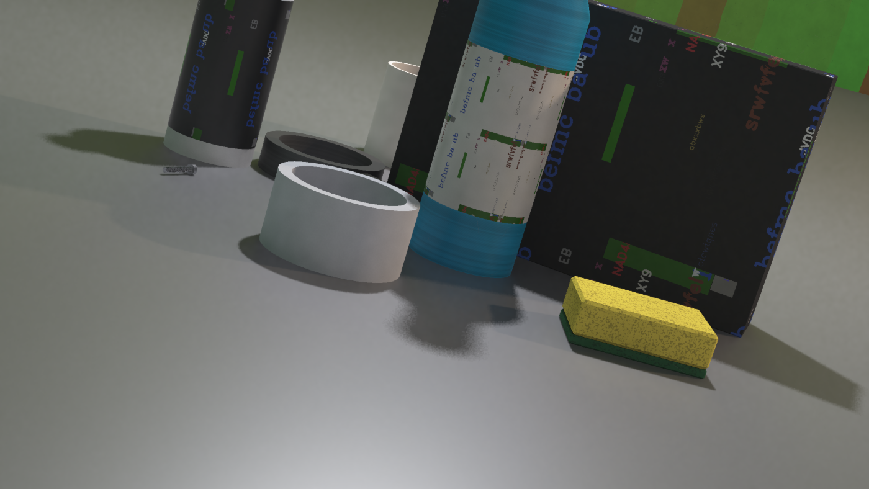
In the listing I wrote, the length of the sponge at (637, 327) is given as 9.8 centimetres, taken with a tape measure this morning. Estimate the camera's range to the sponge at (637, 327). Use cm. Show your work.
Real size = 9.8 cm (from the question)
Edges: (563, 307), (714, 348)
Size in pixels = sqrt((714 - 563)^2 + (348 - 307)^2) = 156 px
Focal length: about 1440 px
Distance = focal length * real size / size in pixels = 1440 * 9.8 / 156 = 90.5 cm
